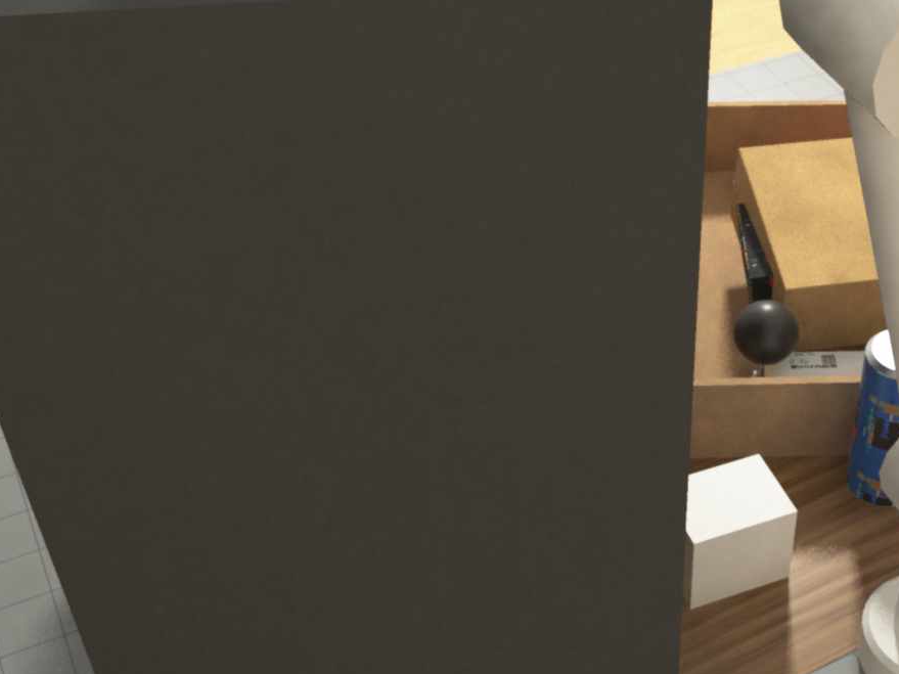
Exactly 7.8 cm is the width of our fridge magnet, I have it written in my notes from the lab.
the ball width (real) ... 4.8 cm
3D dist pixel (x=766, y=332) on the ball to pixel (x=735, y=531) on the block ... 17.9 cm
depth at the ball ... 110.4 cm
